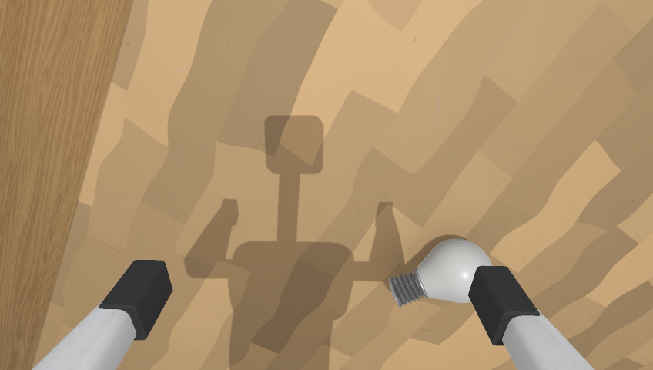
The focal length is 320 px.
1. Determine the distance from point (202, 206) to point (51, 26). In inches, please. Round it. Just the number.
50
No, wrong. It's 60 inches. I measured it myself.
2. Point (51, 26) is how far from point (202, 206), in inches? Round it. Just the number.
60
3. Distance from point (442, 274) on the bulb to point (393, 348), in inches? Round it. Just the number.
7
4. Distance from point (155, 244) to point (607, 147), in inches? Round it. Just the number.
18
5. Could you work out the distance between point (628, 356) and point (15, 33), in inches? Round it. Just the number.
81
